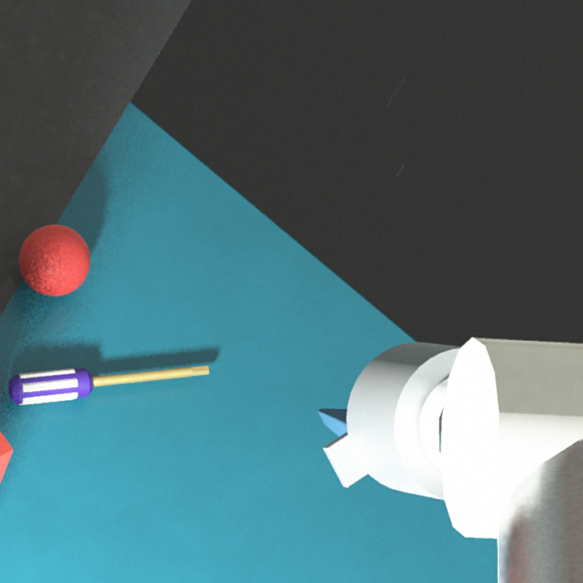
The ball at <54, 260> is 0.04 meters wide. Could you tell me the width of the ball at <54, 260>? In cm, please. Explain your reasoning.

Real span = 4.0 cm, as given
Answer: 4.0 cm
